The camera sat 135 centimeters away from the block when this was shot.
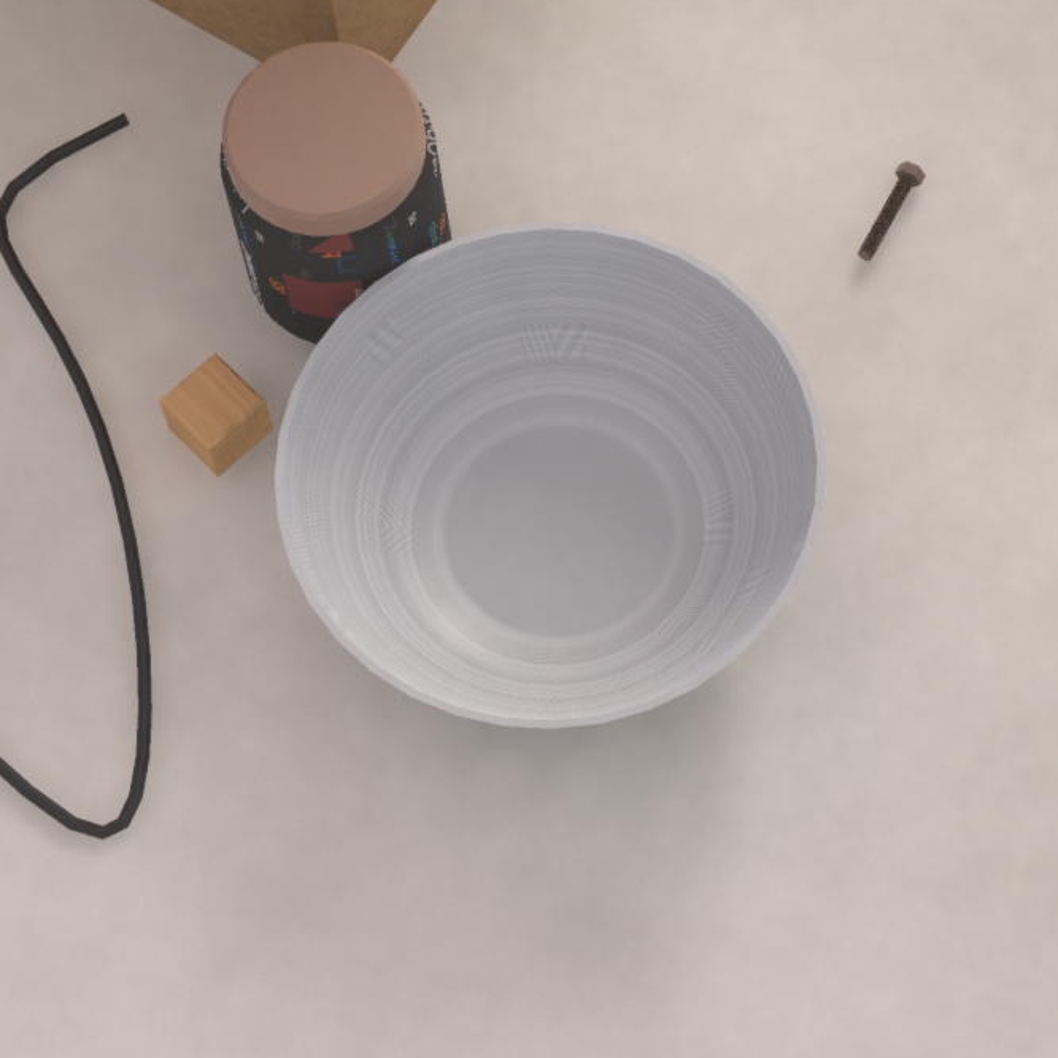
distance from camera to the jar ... 130 centimeters.
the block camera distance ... 135 centimeters.
